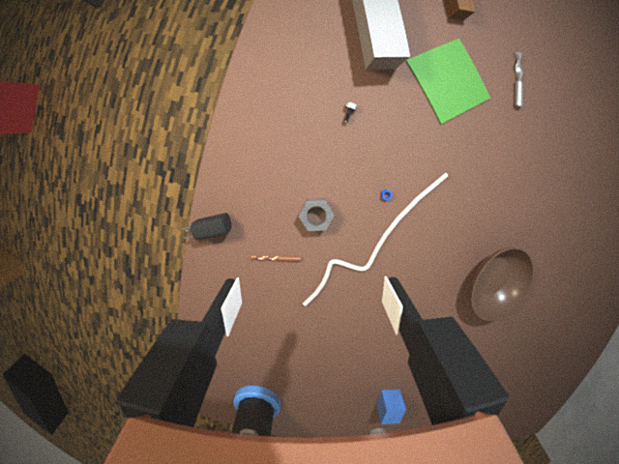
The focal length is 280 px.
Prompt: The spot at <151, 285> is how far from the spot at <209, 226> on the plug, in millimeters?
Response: 1010 mm

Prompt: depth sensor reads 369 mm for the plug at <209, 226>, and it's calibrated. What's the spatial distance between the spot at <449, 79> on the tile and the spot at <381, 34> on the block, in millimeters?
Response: 134 mm

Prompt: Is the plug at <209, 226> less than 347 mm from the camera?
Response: no

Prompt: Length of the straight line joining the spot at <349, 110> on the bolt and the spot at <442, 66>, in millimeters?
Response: 163 mm

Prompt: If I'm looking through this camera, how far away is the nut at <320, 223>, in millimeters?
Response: 387 mm

